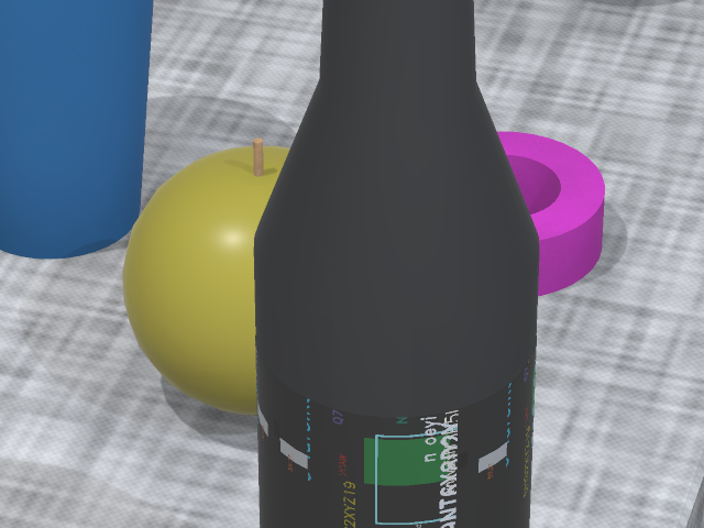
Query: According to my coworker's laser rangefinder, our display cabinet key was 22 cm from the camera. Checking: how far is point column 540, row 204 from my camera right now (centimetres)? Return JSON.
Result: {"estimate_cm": 92.8}
